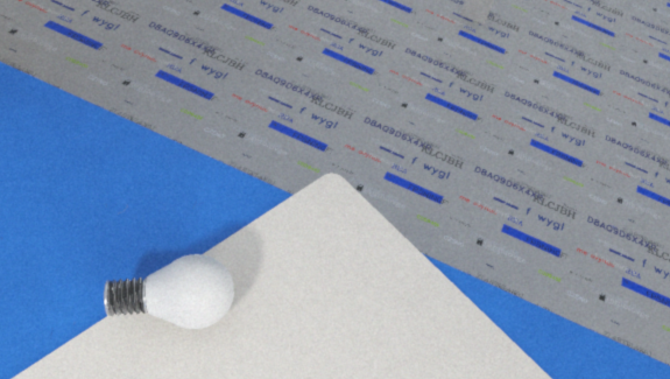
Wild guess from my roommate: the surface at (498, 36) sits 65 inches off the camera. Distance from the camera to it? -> 85 inches
